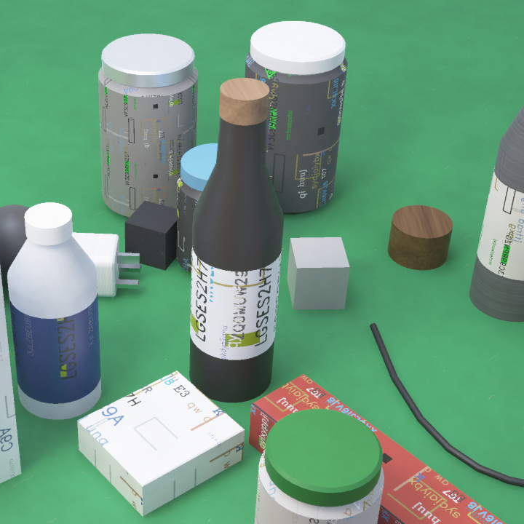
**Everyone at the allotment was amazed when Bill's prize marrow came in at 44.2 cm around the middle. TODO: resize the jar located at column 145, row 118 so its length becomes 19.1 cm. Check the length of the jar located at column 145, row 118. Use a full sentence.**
The span of the jar located at column 145, row 118 along its longest direction is 14.2 cm.

